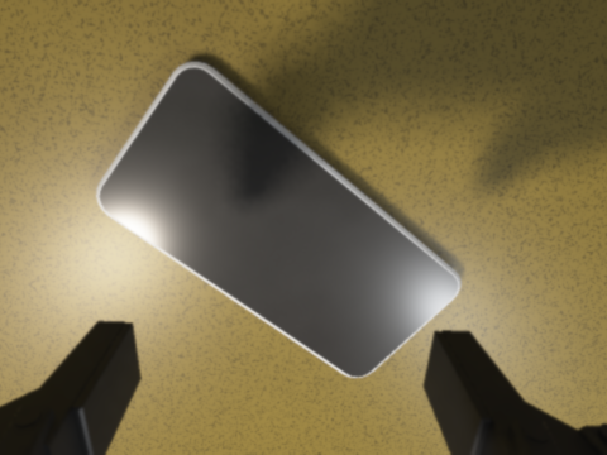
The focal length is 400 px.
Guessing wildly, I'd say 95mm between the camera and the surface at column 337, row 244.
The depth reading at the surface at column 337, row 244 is 178mm.
